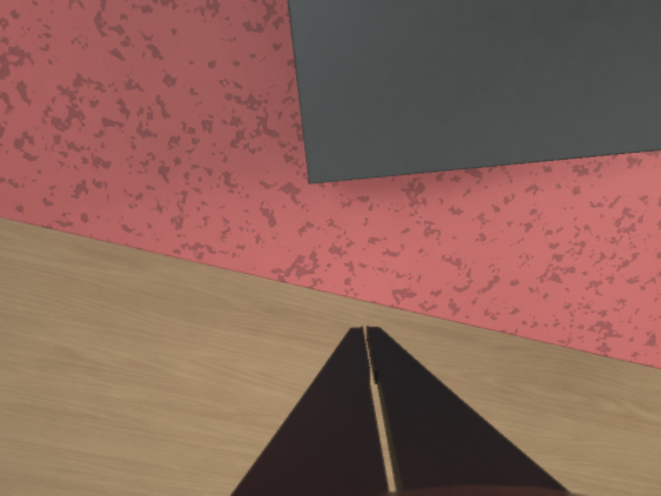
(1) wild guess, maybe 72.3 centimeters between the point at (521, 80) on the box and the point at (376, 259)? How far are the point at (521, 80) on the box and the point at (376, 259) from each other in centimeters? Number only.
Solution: 12.1
